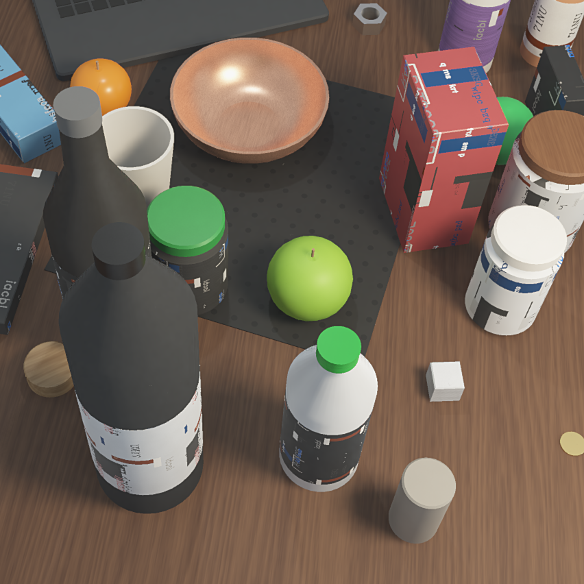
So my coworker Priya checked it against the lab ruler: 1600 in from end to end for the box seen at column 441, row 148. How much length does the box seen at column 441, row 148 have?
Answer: It looks closer to 7.5 in, so I'd double-check that 1600 in.
